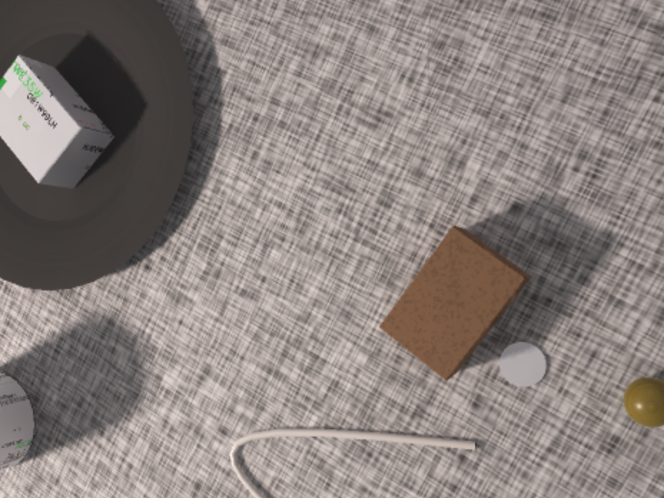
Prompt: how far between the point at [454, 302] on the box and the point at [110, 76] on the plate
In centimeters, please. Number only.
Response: 29.5

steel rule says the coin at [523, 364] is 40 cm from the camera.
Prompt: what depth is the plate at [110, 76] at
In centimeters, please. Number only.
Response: 49.4

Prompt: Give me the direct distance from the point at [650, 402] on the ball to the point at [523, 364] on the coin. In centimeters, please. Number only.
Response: 6.7

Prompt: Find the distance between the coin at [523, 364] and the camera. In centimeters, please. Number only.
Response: 40

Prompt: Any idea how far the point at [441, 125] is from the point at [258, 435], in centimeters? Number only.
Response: 22.3

